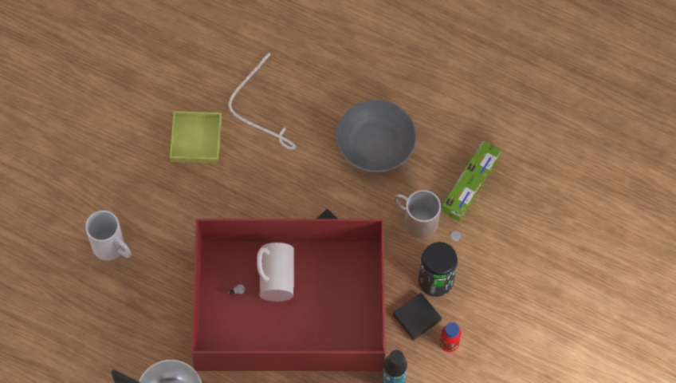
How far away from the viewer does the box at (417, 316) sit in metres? 3.57 meters.
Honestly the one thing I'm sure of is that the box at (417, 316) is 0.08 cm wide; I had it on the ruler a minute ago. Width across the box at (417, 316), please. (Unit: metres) It looks closer to 0.08 meters, so I'd double-check that 0.08 cm.
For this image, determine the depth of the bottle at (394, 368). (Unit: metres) 3.42 meters.
